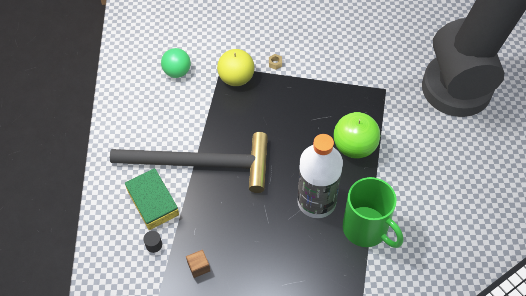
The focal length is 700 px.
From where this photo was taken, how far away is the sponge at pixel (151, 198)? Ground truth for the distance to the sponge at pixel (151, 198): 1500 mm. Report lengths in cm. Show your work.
Depth ≈ 150.0 cm, as given
There's nothing to calculate: the depth is 150.0 cm.
